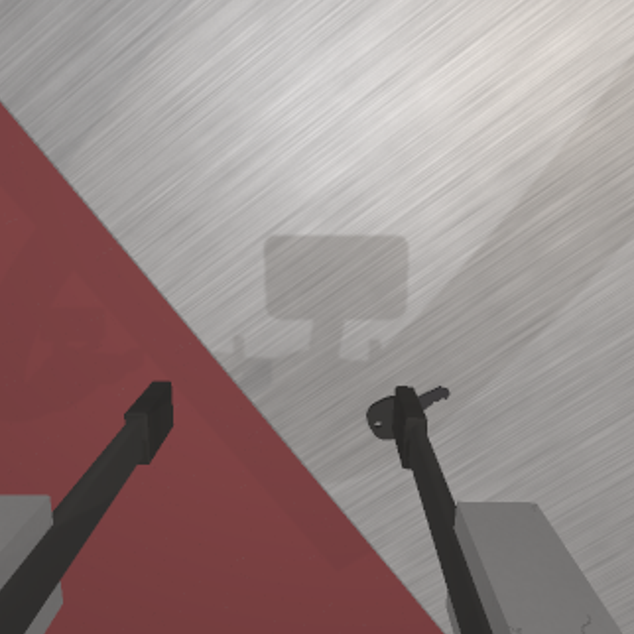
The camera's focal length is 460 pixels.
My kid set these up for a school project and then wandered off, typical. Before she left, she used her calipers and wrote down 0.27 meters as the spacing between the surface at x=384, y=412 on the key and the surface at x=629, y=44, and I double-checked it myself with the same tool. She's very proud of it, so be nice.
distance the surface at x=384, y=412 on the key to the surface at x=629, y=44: 0.27 meters
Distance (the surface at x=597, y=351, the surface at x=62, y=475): 1.51 meters
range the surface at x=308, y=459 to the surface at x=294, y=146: 0.22 meters
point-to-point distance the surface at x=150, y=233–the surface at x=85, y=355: 1.14 meters
